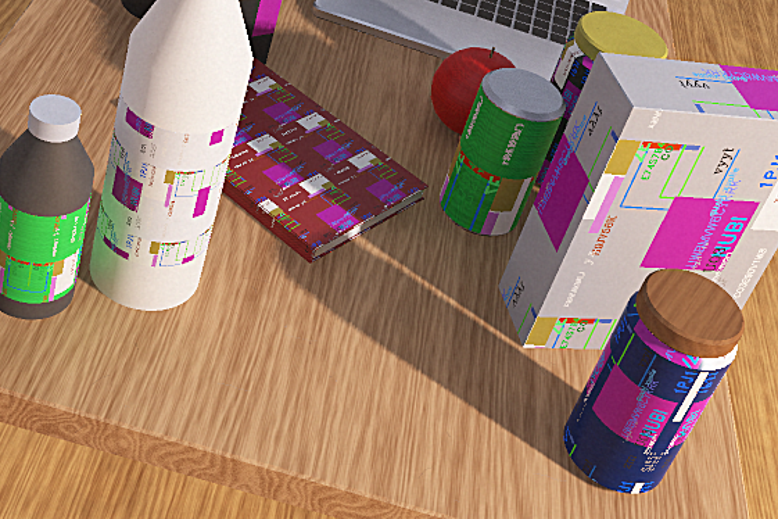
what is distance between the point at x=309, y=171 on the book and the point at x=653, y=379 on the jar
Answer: 0.333 m
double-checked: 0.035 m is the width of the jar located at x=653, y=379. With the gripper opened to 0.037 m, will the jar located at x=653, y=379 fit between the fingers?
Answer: Yep
